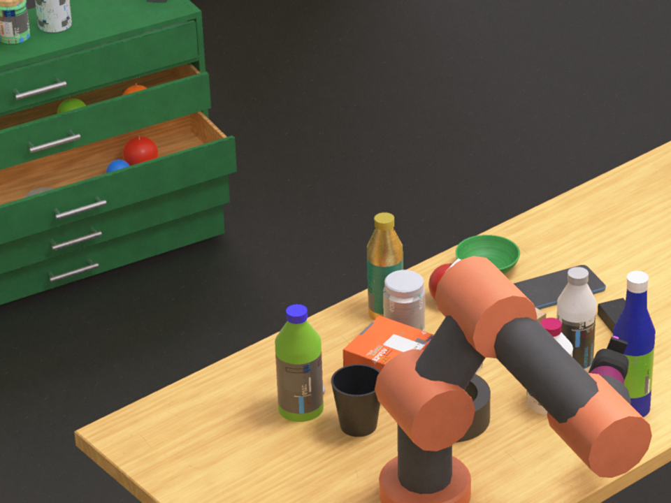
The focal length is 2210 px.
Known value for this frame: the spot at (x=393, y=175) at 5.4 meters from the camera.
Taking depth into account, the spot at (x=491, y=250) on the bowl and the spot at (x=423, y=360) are 0.6 meters apart.
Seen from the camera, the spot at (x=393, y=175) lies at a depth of 5.4 meters.
